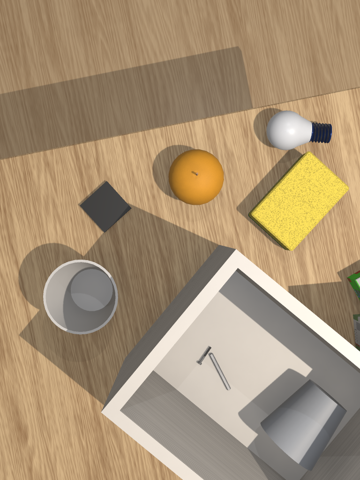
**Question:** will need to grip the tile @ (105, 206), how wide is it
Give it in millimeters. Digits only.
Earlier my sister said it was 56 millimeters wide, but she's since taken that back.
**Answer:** 49

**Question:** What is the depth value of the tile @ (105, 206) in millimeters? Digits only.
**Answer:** 713

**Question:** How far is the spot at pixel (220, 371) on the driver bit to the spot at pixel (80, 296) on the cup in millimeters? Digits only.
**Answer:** 213

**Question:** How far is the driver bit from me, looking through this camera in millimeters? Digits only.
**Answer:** 714

